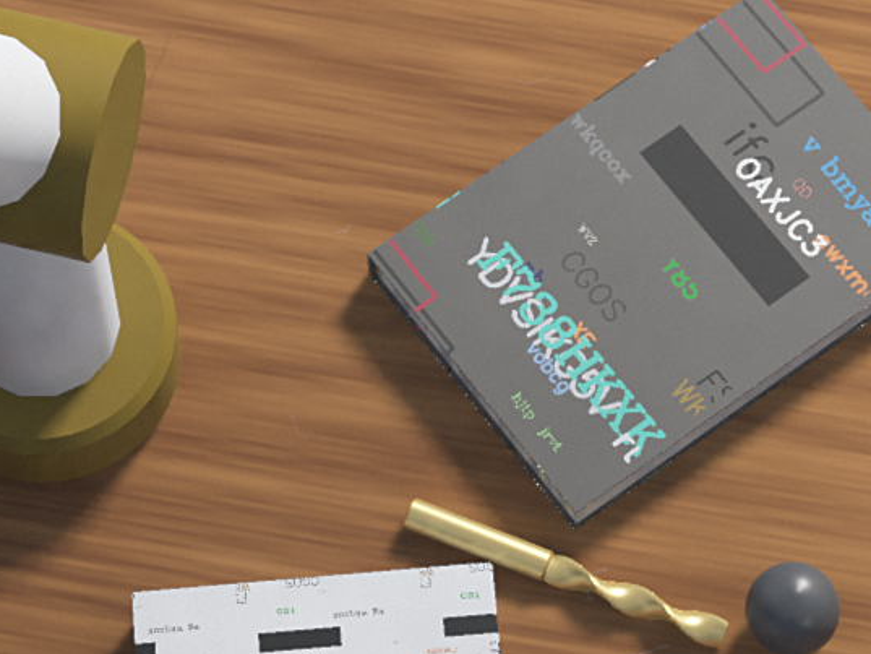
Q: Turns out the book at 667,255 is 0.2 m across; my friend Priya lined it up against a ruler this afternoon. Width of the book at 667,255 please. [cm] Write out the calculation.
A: Real span = 20.0 cm (your figure)
Answer: 20.0 cm
